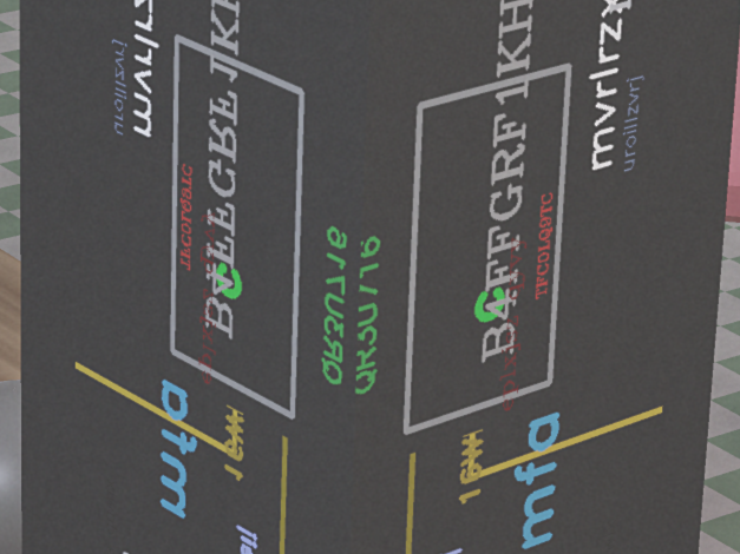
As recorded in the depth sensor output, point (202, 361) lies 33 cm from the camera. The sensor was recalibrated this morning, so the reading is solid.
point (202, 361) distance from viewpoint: 33 cm
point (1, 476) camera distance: 43.2 cm
